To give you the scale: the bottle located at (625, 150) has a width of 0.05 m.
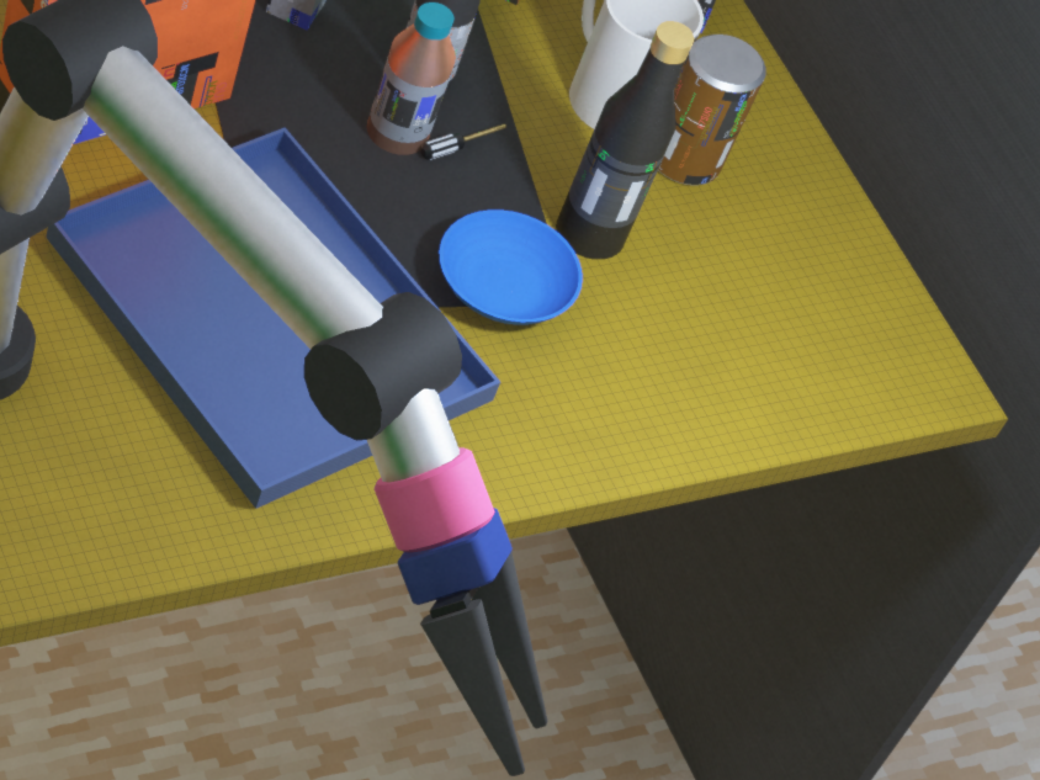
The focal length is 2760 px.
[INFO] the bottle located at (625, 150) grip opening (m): 0.05
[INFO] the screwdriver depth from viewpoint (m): 2.02
